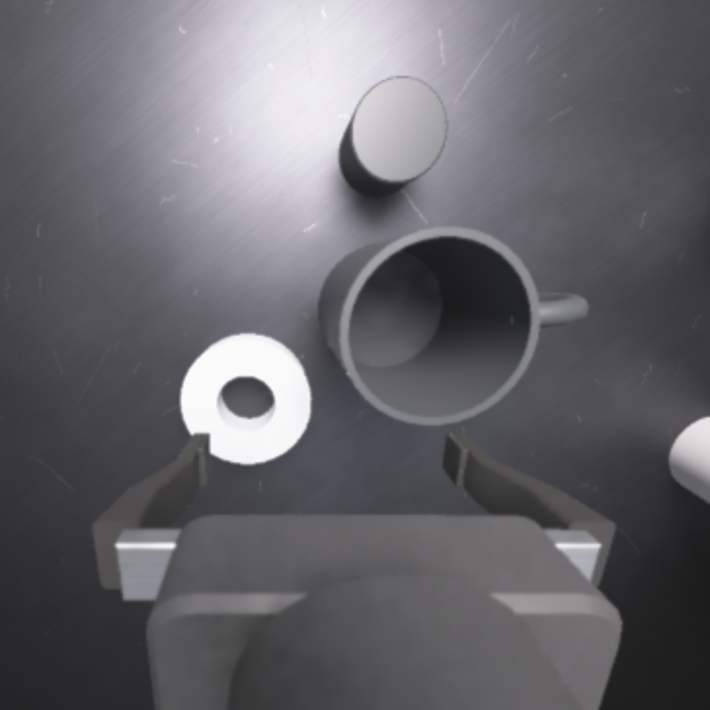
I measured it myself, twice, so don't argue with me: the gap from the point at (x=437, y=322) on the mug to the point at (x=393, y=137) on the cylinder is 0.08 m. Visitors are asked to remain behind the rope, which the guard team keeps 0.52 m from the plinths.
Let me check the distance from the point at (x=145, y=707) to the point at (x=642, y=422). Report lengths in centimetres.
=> 31.2 cm
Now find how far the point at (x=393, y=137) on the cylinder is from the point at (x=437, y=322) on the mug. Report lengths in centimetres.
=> 8 cm
